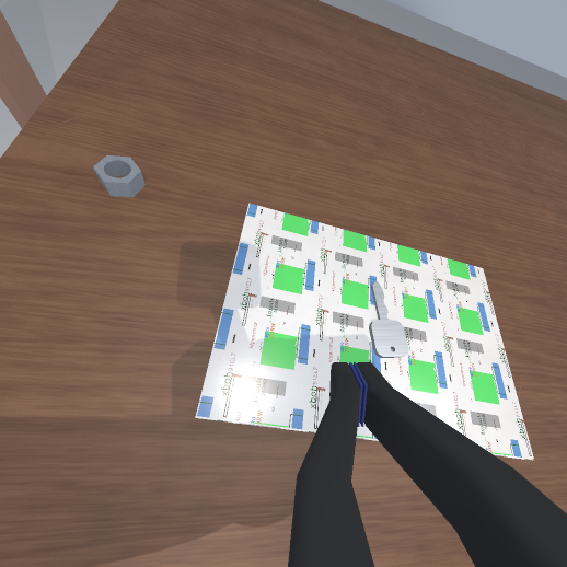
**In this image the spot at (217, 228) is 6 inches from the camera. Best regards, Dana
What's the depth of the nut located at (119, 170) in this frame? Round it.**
6 inches

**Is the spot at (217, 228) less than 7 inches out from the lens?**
yes

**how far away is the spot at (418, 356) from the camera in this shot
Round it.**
5 inches

